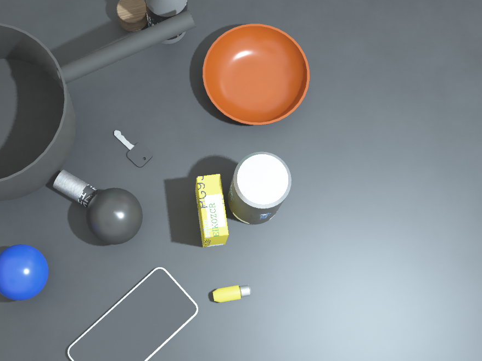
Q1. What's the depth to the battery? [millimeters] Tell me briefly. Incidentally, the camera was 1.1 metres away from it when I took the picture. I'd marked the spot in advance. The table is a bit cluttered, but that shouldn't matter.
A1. Using the given value, 1100 millimetres.

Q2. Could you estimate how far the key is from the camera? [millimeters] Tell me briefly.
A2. 1137 millimetres from the camera.

